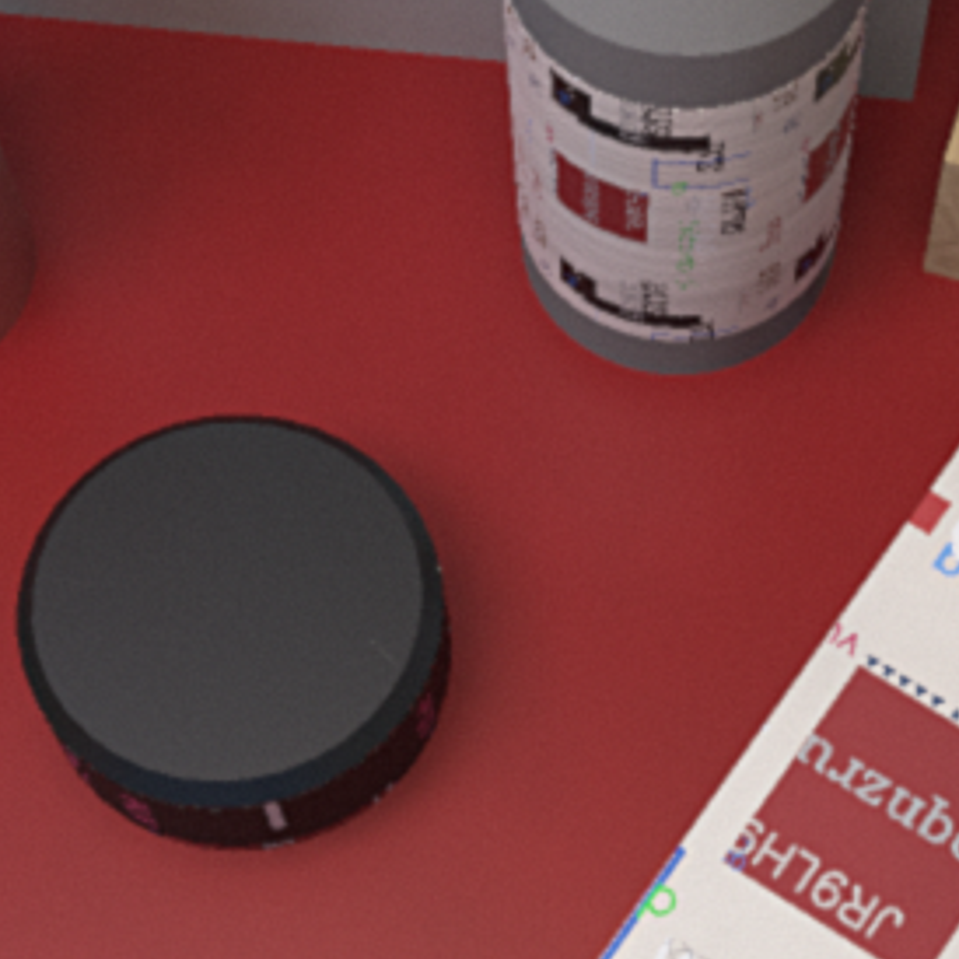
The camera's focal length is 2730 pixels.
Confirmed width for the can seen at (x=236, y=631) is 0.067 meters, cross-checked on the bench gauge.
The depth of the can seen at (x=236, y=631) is 0.432 meters.
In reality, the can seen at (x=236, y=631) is 0.067 meters wide.
